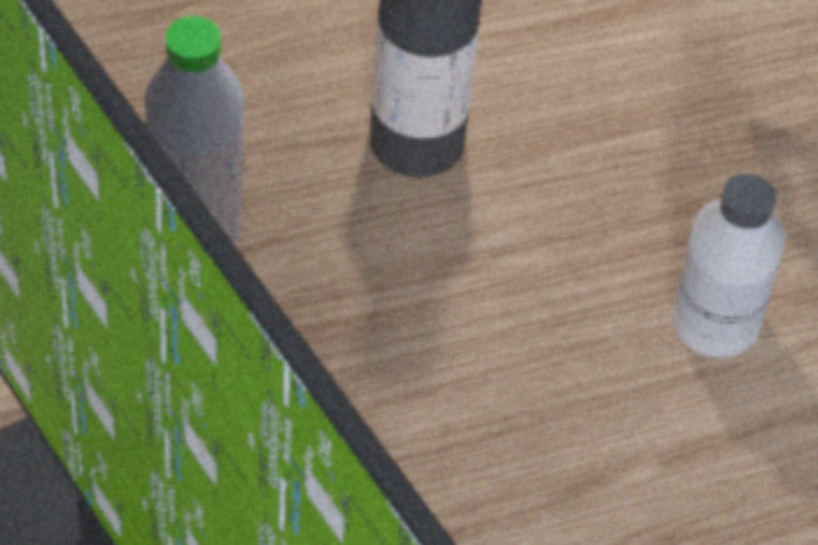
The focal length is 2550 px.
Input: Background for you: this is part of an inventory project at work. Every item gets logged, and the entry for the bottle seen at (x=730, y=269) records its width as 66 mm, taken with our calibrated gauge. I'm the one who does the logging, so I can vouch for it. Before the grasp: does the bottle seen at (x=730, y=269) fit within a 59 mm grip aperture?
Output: no
